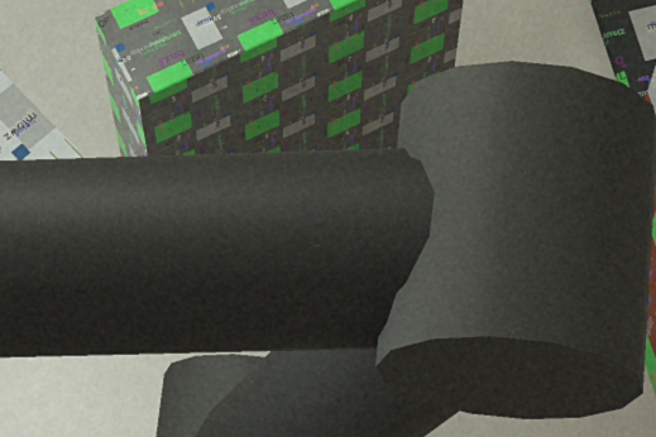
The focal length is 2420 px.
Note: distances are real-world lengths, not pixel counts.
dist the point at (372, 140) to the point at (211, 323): 59.5 cm
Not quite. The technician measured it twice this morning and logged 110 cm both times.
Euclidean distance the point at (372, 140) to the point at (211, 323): 110 cm
